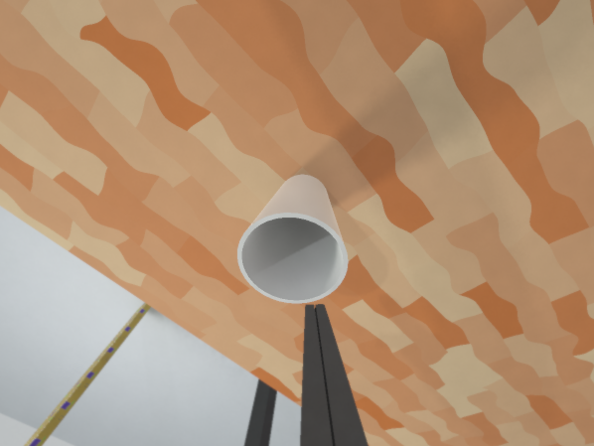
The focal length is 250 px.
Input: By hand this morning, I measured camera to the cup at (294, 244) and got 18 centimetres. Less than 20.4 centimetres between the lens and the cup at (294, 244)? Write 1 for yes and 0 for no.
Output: 1
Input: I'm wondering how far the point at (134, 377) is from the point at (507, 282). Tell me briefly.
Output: I get 215.1 centimetres.
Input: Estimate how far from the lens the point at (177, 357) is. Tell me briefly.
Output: The depth is 149.7 centimetres.
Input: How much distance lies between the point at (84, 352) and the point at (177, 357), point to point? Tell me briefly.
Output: Straight line: 62.2 centimetres.
